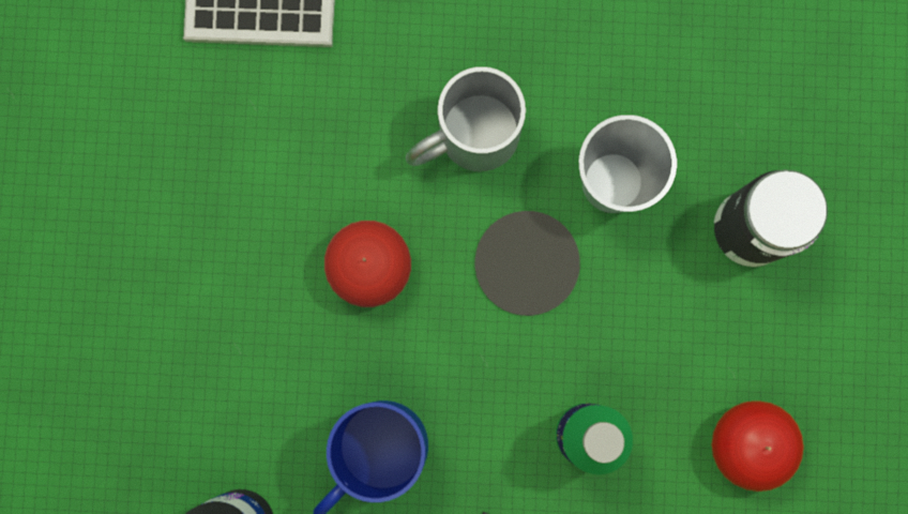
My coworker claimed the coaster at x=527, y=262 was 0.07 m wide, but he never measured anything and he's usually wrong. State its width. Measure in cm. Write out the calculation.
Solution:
Distance from the camera ≈ 116.8 cm
Endpoints: (475, 263), (579, 263)
Apparent size = 579 - 475 = 104 px
Focal length ≈ 1340 px
Actual size = distance from the camera * apparent size / focal length = 116.8 * 104 / 1340 = 9.1 cm
